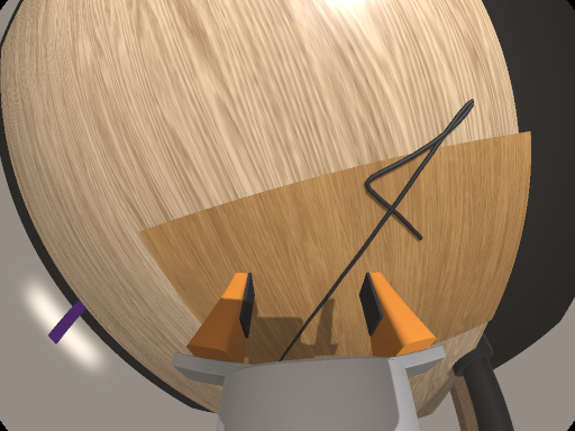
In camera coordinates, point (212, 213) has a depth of 17.2 centimetres.
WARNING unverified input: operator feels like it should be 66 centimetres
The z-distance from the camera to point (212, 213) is 17.2 centimetres.
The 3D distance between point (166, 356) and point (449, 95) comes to 54.4 centimetres.
